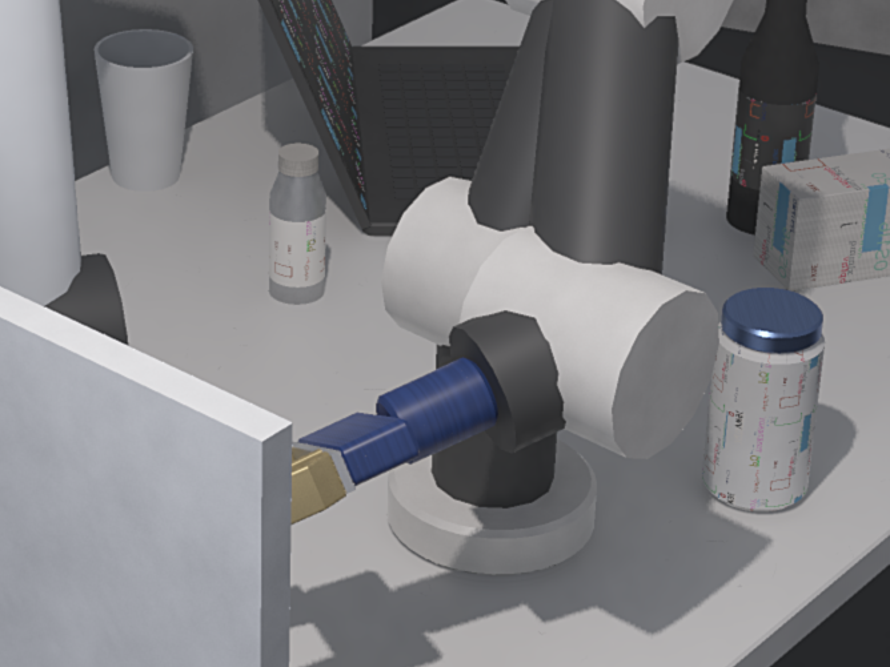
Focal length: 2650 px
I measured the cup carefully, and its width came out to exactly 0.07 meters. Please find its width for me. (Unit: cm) 7
